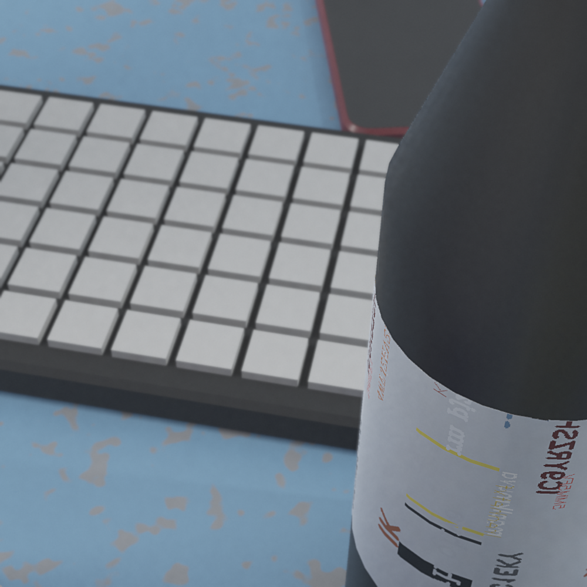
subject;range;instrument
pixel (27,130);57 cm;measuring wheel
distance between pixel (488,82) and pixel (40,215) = 32 cm
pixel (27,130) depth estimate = 57 cm
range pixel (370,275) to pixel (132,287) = 10 cm
